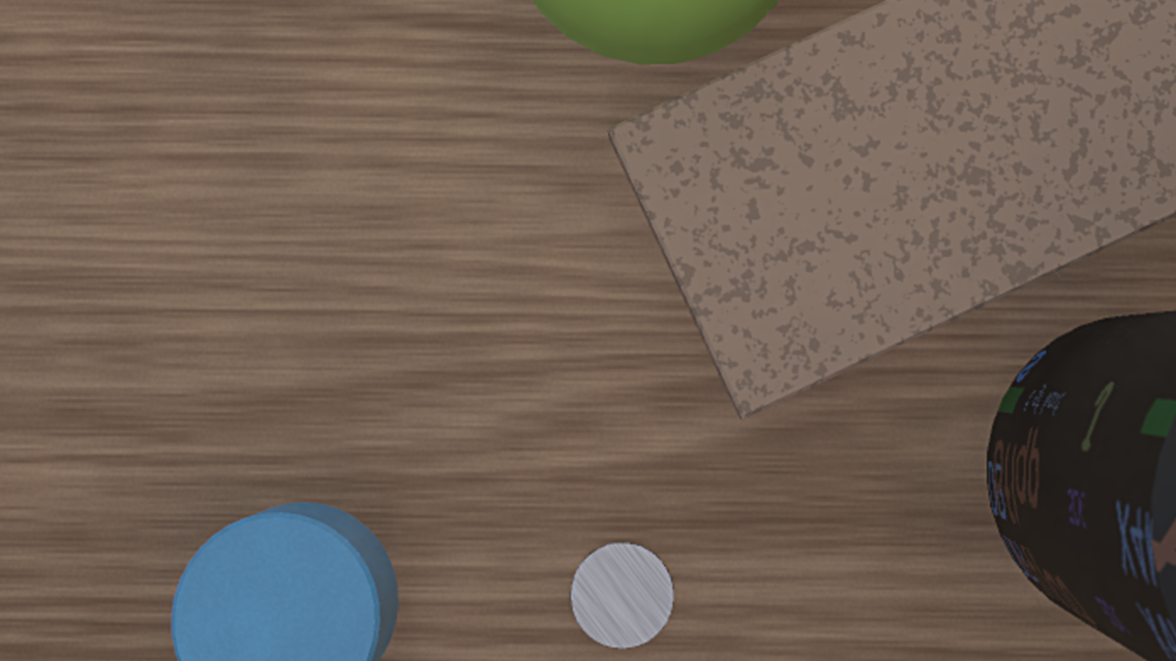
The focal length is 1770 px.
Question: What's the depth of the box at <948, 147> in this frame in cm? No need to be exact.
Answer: 38

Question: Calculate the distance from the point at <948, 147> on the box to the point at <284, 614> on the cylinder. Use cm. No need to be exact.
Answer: 17

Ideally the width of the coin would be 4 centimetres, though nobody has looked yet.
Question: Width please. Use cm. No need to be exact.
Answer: 2

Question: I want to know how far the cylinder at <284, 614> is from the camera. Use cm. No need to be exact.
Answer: 36

